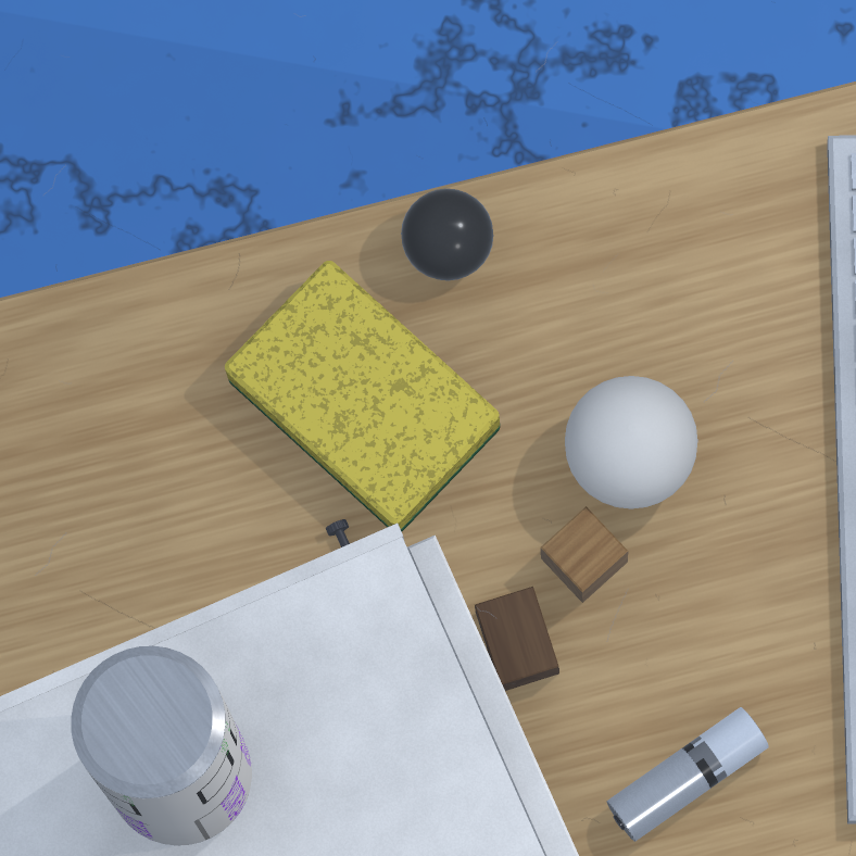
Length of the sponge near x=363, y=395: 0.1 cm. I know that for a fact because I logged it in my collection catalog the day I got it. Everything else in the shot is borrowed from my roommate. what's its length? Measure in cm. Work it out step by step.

0.1 cm can't be right, so I'll go by the picture.
Depth ≈ 195.9 cm
Endpoints: (273, 314), (452, 478)
Size in pixels = √((452 - 273)² + (478 - 314)²) = 243 px
Focal length ≈ 4590 px
Physical size = depth · size in pixels / focal length = 195.9 · 243 / 4590 = 10.4 cm
